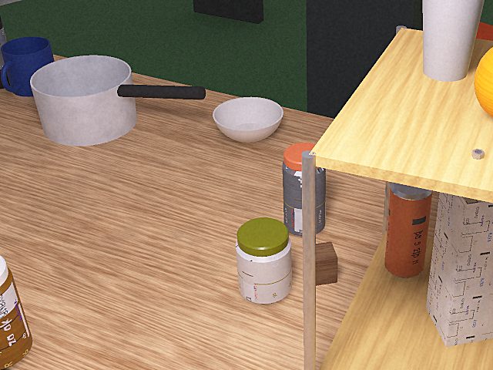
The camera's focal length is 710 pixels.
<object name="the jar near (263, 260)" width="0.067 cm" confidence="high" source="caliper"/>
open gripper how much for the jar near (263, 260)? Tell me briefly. 0.067 cm can't be right. It looks like about 0.067 m.
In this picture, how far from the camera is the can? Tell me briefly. Approximately 0.894 m.
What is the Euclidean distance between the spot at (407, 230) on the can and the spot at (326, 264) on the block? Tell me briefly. My estimate is 0.117 m.
